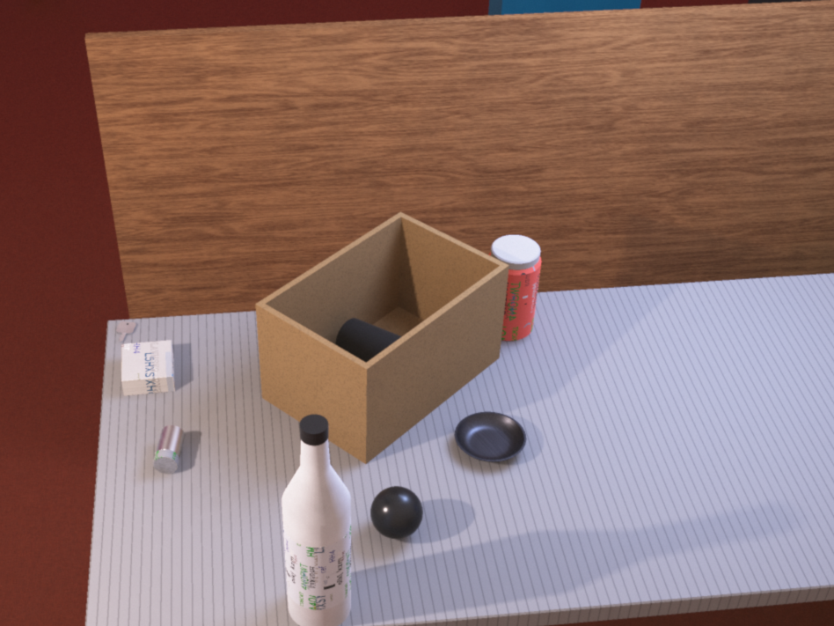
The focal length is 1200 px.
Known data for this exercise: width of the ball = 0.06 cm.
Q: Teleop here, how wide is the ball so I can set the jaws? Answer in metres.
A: I think there's been a mix-up: it looks like 0.06 metres, not 0.06 cm.
